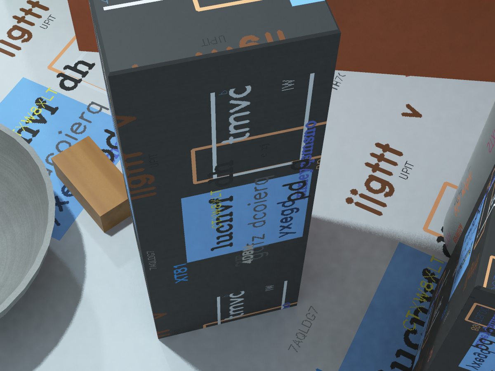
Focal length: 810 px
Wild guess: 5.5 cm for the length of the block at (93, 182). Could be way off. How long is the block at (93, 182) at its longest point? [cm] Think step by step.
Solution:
Depth ≈ 42.5 cm
Endpoints: (67, 148), (126, 218)
Span in pixels = √((126 − 67)² + (218 − 148)²) = 92 px
Physical span = depth × span in pixels ÷ focal length = 42.5 × 92 ÷ 810 = 4.8 cm
